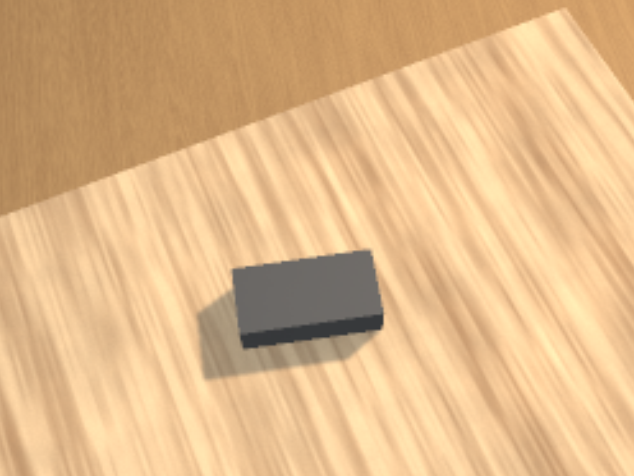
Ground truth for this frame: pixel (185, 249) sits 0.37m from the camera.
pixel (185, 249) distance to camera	0.37m
